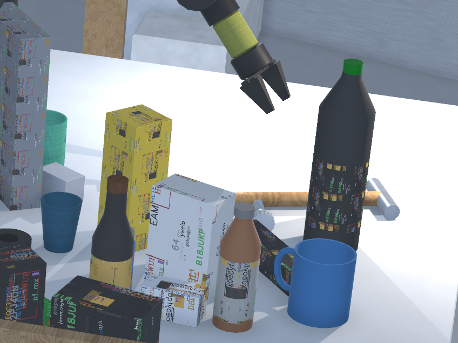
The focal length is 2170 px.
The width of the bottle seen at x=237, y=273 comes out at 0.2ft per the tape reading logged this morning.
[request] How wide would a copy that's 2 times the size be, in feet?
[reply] 0.4ft.
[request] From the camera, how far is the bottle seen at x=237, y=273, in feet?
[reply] 10.6ft.
